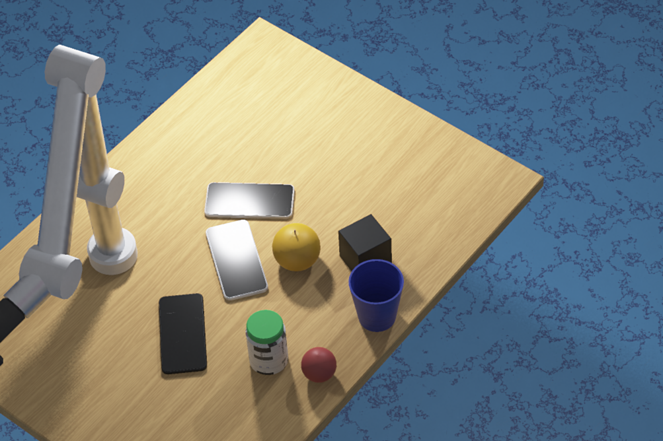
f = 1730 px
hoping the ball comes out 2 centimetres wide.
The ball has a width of 6 centimetres.
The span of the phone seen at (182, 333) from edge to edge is 7 centimetres.
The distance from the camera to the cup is 283 centimetres.
